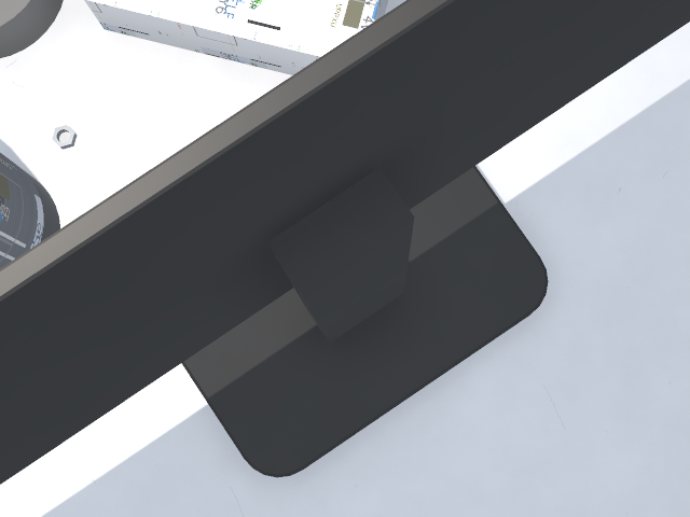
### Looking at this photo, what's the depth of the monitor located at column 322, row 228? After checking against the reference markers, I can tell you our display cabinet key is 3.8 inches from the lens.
Approximately 20 inches

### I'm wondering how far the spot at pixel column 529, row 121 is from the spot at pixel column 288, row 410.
Approximately 9.4 inches

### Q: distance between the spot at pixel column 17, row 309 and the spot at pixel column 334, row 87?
Approximately 4.5 inches

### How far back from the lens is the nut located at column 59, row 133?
Approximately 31.6 inches

